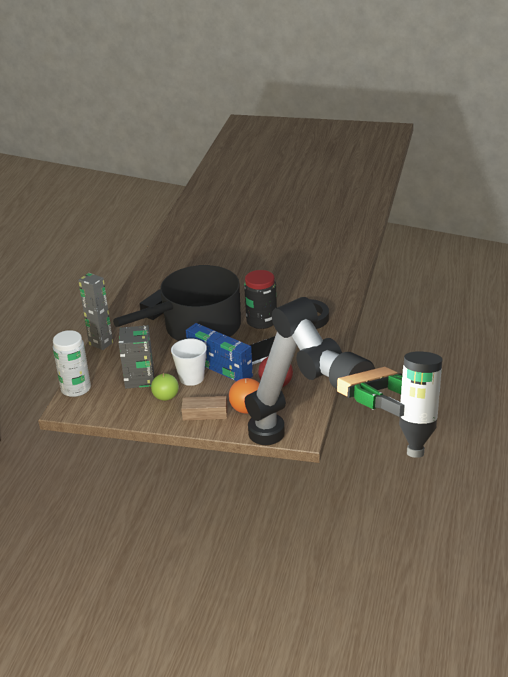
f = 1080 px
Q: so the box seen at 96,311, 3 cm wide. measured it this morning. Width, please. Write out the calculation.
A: Actual size = 3.0 cm, as given
So the width is 3.0 cm.
